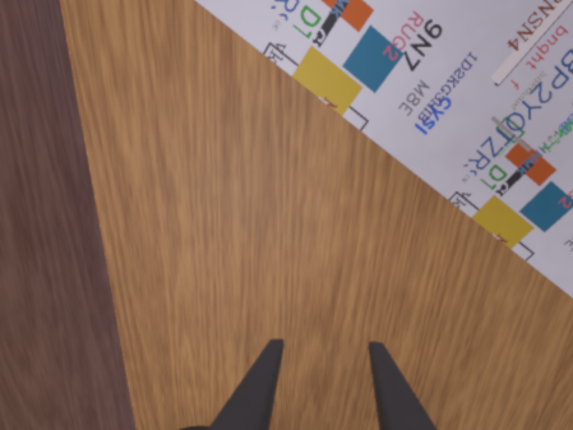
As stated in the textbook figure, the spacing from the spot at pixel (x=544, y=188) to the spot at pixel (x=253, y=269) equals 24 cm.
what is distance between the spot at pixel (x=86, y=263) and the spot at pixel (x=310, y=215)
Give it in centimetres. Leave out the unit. 79.8
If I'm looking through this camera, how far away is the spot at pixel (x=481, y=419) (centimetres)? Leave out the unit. 30.2
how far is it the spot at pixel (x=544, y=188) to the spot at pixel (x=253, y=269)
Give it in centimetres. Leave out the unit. 24
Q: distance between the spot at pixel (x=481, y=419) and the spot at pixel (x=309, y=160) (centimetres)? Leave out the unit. 31.5
